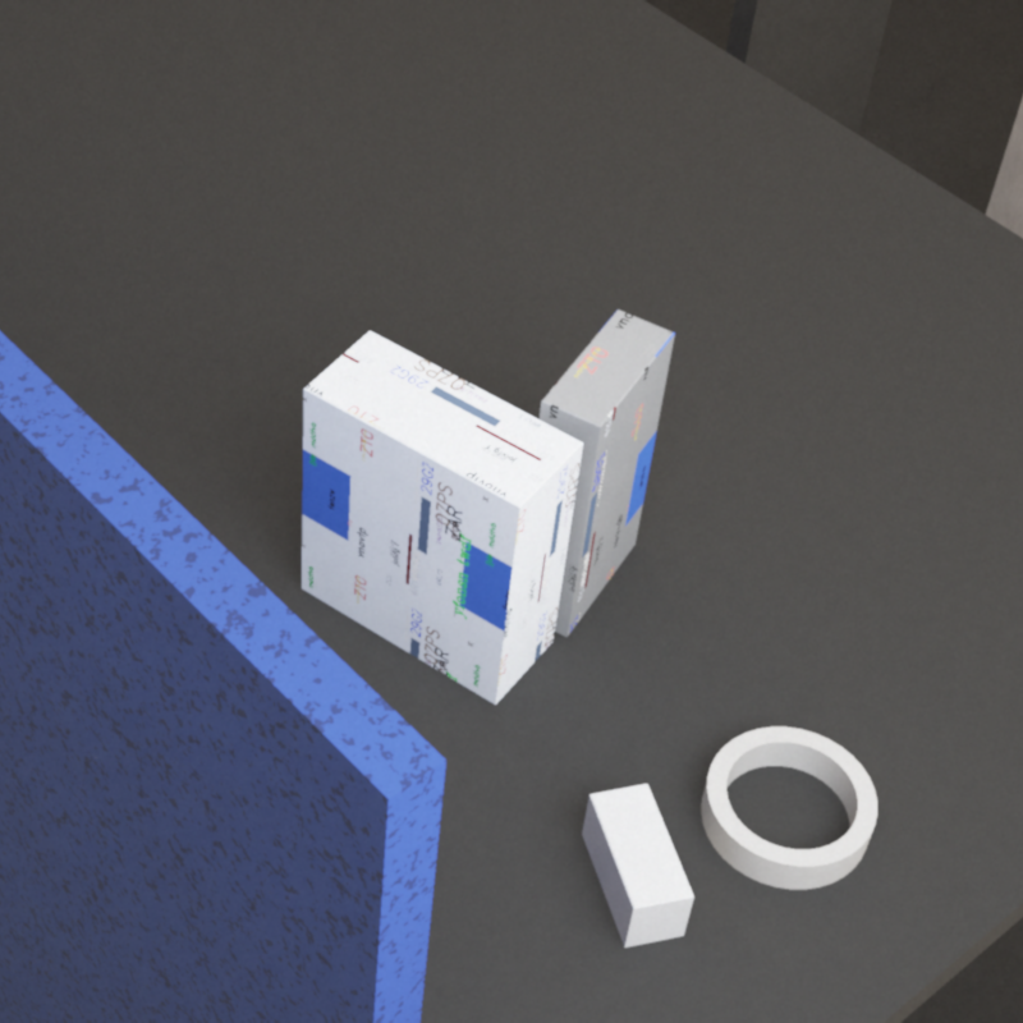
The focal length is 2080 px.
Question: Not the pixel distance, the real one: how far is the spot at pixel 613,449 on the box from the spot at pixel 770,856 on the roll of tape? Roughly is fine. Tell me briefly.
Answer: 25 centimetres or so.

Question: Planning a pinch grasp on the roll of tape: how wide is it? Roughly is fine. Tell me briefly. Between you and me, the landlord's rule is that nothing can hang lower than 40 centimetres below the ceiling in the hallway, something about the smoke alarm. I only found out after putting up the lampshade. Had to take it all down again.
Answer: Around 10 centimetres, I'd say.

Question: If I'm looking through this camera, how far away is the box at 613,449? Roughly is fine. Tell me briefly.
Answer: The depth is 122 centimetres.

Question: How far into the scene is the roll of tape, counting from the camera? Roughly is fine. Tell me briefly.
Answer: It's 118 centimetres away.

